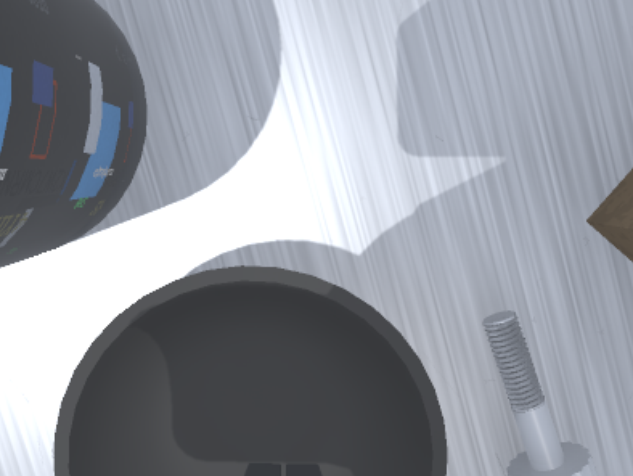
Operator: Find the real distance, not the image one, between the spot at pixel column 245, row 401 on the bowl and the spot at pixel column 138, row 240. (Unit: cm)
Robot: ~4.5 cm
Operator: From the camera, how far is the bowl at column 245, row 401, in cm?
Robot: The camera is 17 cm from the bowl at column 245, row 401.
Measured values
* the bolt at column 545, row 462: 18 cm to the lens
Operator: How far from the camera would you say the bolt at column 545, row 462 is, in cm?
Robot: The camera is 18 cm from the bolt at column 545, row 462.
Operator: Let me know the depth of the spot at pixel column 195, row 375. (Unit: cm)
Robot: The depth is 18.5 cm.
